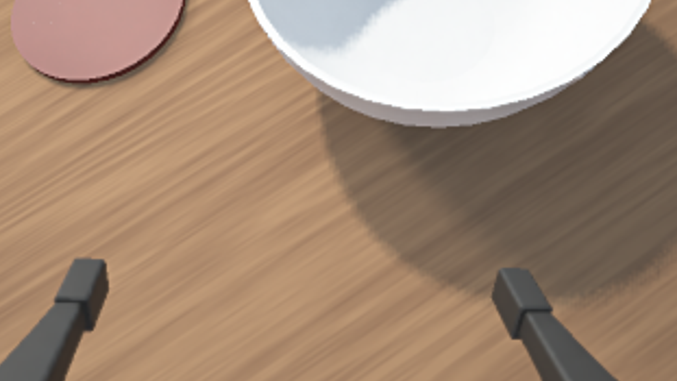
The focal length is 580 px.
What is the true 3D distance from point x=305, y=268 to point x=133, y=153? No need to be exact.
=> 4 in.
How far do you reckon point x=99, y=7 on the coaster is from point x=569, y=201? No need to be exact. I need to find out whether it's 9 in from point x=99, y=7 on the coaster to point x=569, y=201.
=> 10 in.
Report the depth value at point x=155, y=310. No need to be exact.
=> 10 in.
